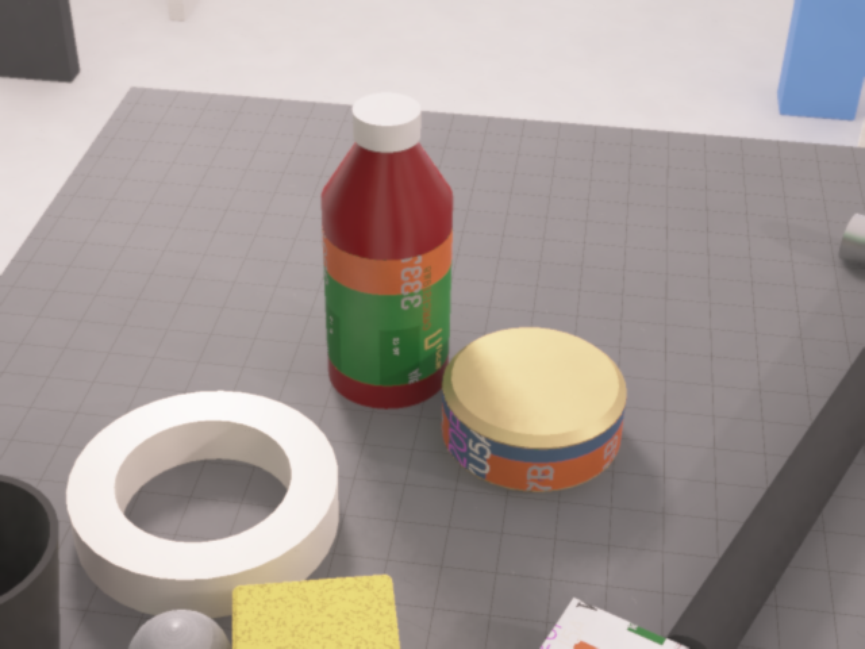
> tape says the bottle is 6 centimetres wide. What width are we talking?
6 centimetres
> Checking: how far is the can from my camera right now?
roughly 61.3 centimetres
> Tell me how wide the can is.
roughly 8.3 centimetres
